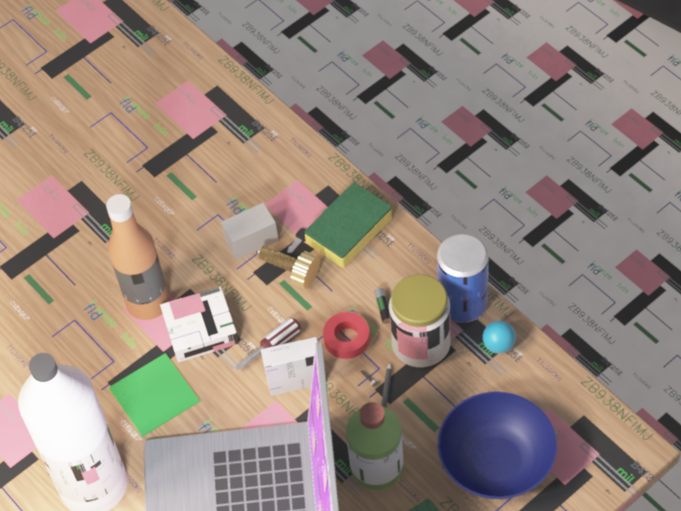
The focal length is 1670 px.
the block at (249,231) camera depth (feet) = 7.5
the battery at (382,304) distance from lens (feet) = 7.4
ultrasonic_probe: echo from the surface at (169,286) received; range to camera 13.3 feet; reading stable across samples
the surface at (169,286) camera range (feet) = 13.3
